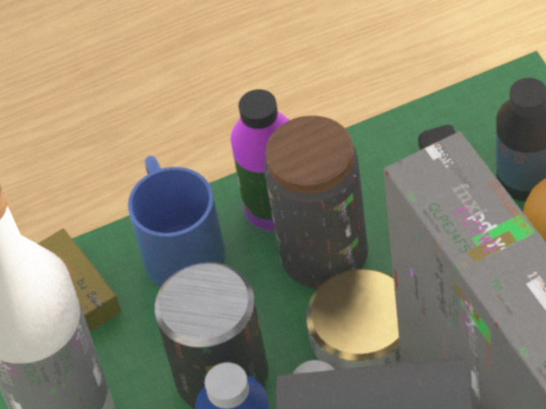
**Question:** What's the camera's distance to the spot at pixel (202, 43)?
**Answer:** 247.3 cm.

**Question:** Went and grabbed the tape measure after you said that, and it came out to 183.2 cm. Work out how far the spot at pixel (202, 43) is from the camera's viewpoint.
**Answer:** 183.2 cm.

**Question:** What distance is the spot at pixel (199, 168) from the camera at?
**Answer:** 174 cm.

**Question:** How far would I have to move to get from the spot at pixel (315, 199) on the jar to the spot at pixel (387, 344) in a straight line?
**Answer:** 9.4 cm.

